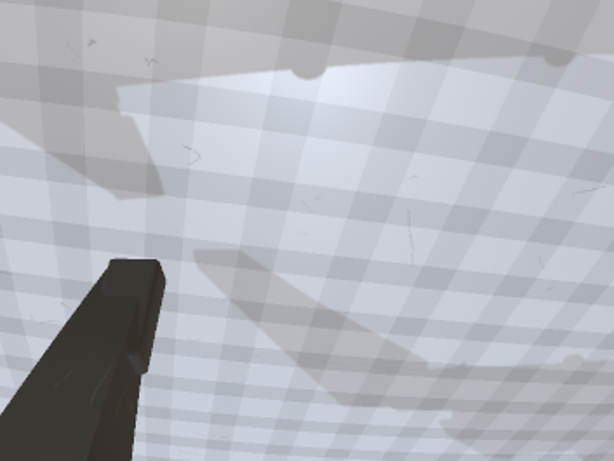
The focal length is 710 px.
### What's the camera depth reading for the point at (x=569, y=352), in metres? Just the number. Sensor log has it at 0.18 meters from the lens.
0.18

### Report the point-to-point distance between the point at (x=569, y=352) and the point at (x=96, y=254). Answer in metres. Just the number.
0.122

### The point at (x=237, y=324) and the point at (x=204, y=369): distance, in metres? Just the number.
0.024

